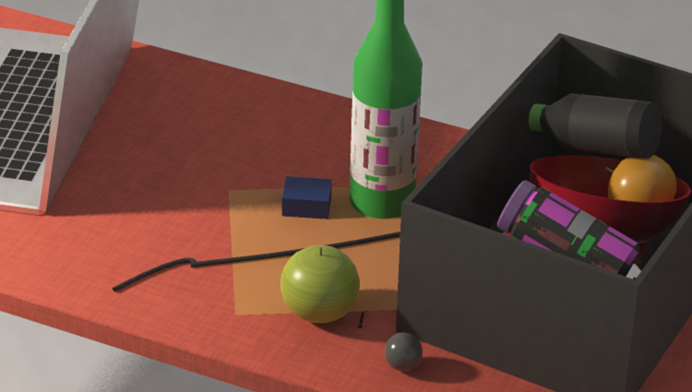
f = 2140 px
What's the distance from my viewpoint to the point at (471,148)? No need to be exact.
Depth: 2.3 m.

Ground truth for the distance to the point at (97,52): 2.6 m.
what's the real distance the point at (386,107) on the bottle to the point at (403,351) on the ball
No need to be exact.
0.3 m

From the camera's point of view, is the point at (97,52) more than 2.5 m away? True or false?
True

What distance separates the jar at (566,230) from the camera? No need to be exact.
The camera is 2.3 m from the jar at (566,230).

